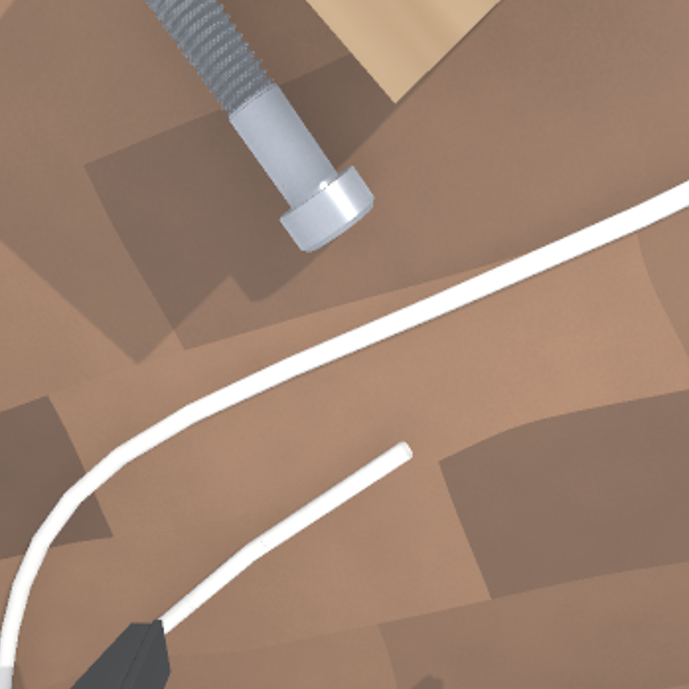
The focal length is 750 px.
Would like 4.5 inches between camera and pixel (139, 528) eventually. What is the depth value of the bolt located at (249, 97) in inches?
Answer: about 5.7 inches
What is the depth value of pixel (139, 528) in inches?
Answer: about 8 inches
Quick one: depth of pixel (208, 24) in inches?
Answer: about 5.6 inches
